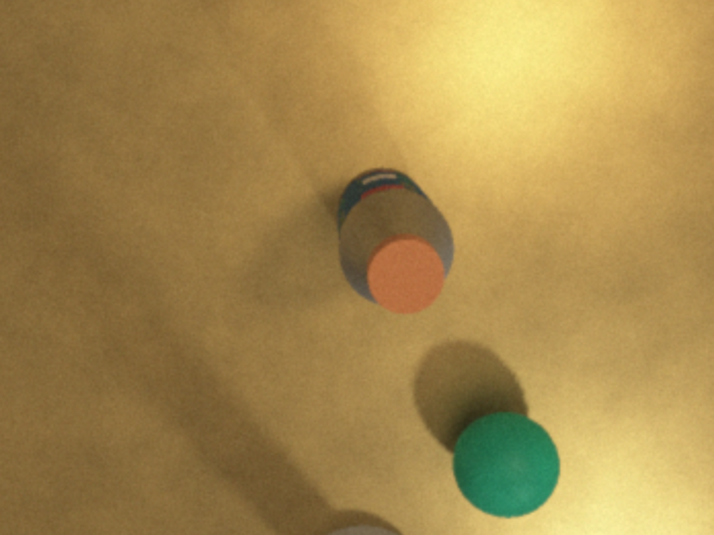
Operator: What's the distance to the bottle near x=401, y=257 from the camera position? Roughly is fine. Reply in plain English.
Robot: Roughly 30 centimeters.
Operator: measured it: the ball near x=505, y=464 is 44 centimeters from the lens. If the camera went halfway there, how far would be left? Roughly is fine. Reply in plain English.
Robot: Going by the figure you gave, it's 22 centimeters.
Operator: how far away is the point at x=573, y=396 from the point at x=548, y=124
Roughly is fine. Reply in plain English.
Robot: It comes to 17 centimeters.
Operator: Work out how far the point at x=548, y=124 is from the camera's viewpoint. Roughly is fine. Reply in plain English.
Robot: Depth: 46 centimeters.
